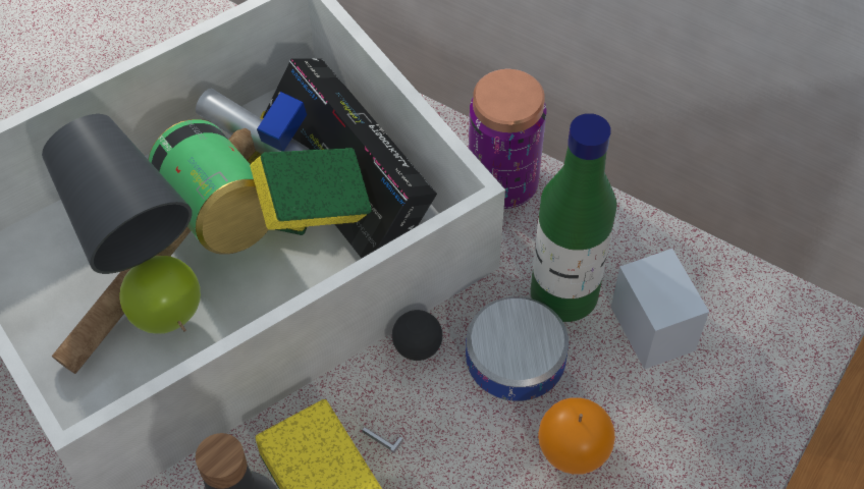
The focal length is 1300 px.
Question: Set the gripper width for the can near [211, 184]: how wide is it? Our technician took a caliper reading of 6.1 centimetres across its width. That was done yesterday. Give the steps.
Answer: Physical span ≈ 6.1 cm (given)
There's nothing to calculate: the width is 6.1 cm.
